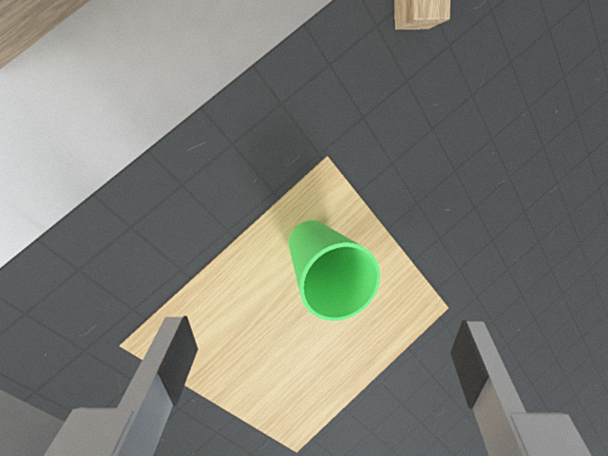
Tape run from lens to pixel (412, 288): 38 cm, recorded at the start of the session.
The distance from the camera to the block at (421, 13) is 26.2 cm.
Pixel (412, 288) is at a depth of 38 cm.
